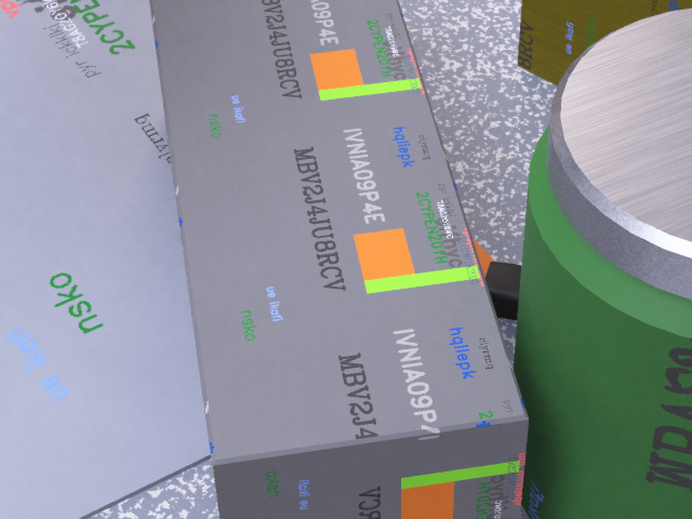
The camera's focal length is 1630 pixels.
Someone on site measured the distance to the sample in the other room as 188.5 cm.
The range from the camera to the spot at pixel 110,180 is 49.6 cm.
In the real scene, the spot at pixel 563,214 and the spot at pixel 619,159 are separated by 1.7 cm, point to point.
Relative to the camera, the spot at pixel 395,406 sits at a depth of 34.4 cm.
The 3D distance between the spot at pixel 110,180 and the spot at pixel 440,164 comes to 13.8 cm.
